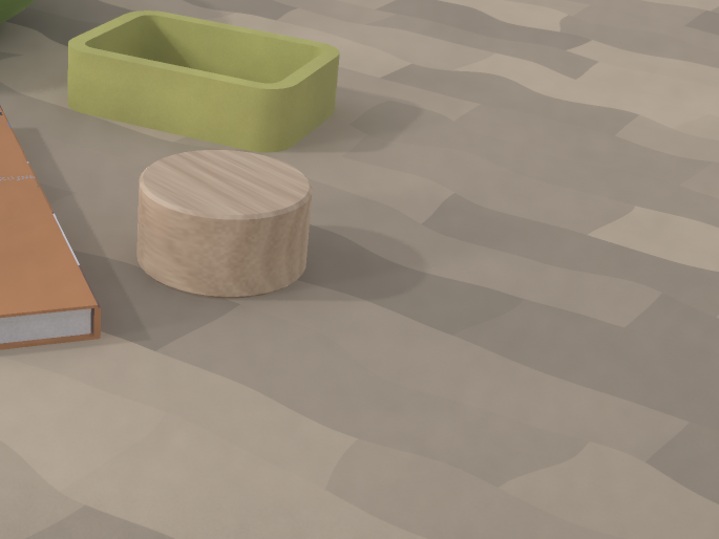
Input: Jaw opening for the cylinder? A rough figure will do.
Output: Approximately 0.06 meters.
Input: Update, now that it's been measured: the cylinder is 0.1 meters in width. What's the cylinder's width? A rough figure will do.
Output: 0.1 meters.
